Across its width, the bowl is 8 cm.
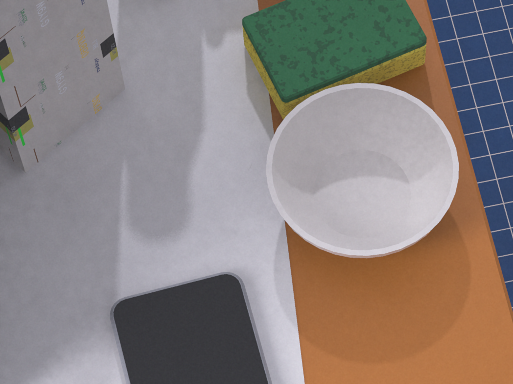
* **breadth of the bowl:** 8 cm
